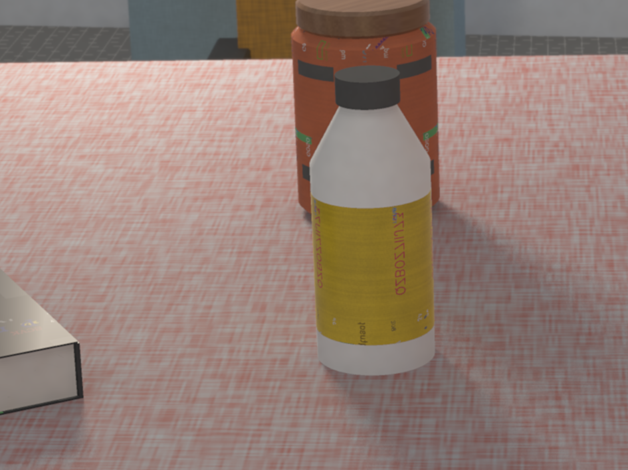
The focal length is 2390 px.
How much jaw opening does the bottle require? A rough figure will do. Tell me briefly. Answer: Around 6 cm across.
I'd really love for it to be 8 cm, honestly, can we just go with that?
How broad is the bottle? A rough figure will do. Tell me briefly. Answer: Something like 6 cm.
